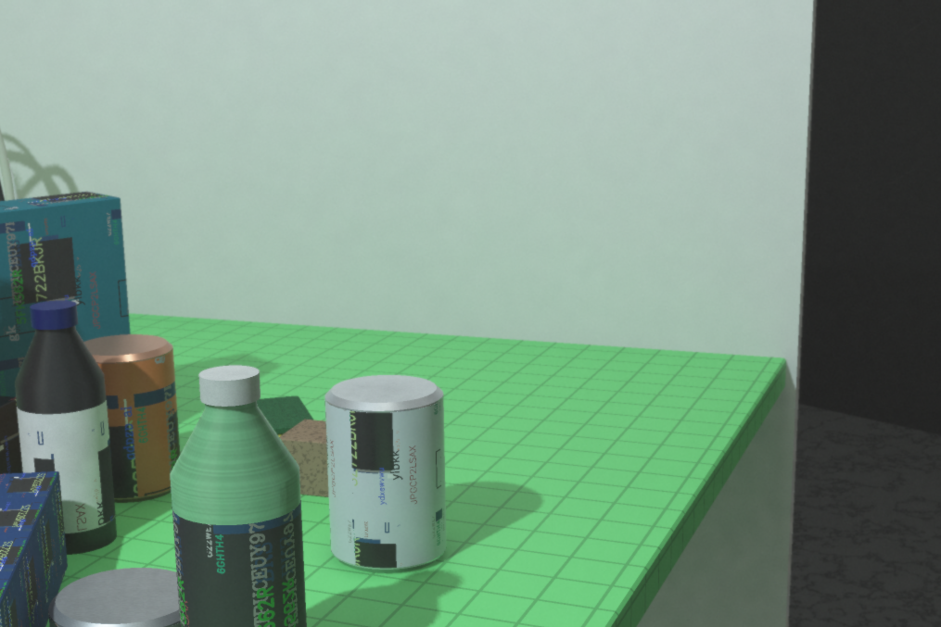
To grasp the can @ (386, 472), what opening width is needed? 72 mm
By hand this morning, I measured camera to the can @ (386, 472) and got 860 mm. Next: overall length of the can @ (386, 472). 123 mm
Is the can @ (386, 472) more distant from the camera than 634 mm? yes
